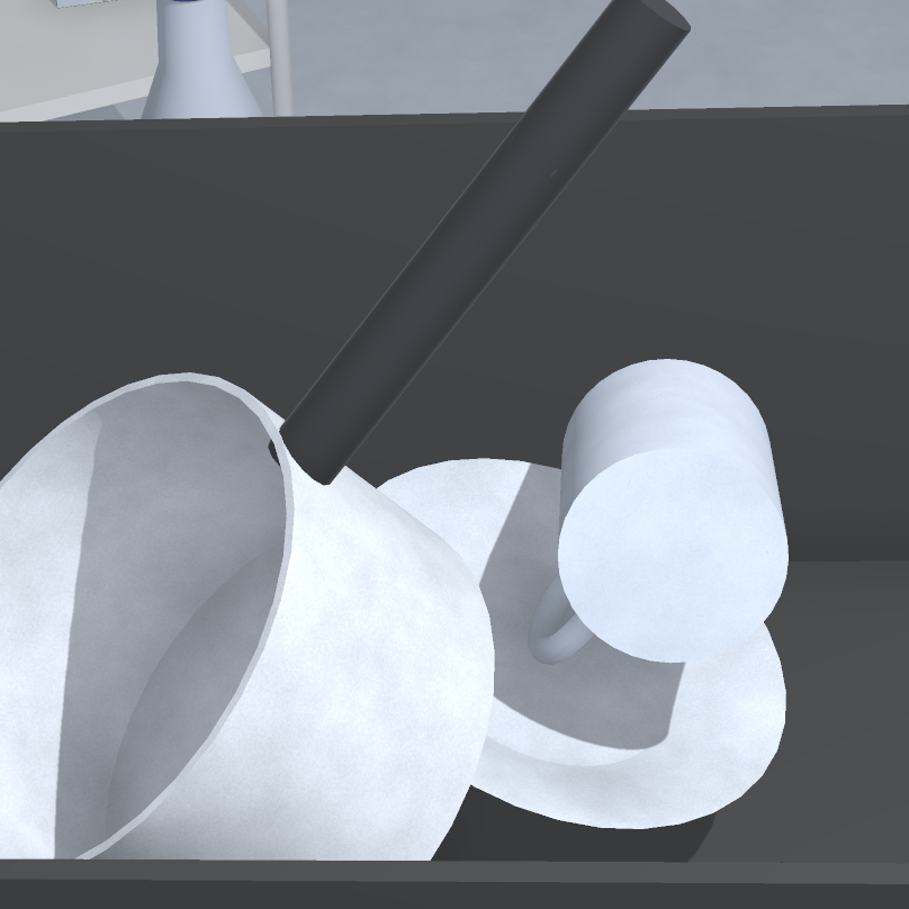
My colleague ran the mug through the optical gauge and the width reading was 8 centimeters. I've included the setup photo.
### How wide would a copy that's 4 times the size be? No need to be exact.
32 centimeters.

